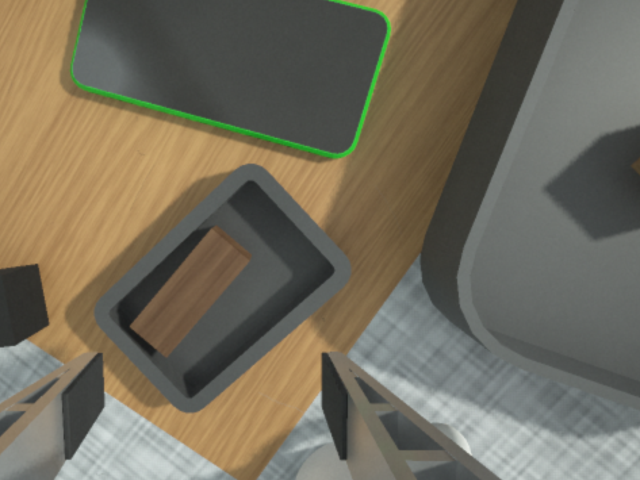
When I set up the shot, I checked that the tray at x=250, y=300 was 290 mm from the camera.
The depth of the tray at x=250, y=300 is 290 mm.
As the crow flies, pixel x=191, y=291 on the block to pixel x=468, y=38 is 216 mm.
